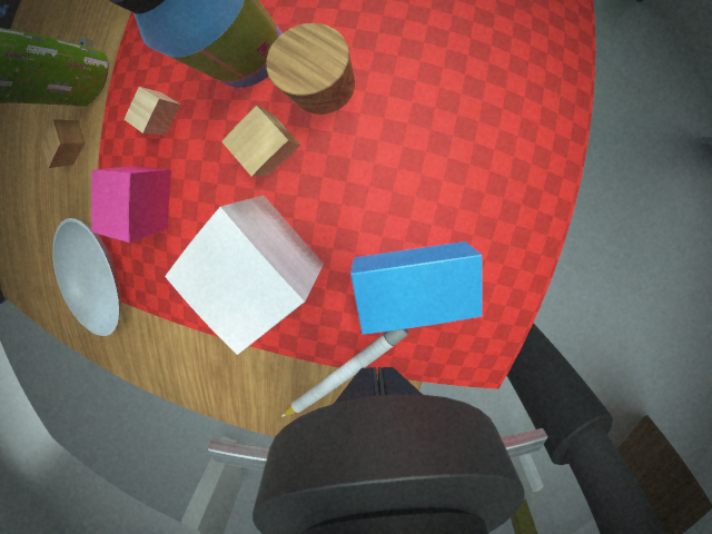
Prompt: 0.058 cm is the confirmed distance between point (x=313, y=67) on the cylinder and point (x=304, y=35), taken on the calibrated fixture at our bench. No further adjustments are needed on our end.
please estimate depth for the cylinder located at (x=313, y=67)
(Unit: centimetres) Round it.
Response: Roughly 10 cm.

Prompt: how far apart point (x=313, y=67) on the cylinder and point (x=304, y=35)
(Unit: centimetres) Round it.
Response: 0.058 cm can't be right. It looks like about 2 cm.

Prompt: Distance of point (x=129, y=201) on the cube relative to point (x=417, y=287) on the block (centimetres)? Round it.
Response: roughly 18 cm

